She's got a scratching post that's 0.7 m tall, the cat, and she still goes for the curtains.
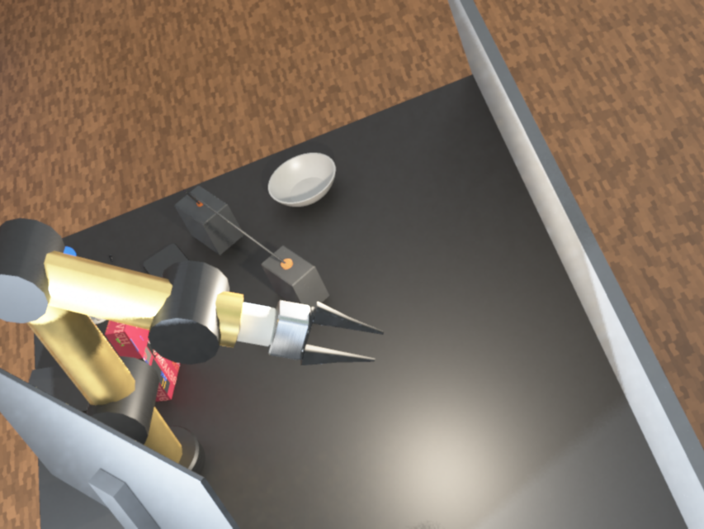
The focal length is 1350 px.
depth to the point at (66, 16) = 5.17 m
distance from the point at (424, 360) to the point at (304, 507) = 0.31 m
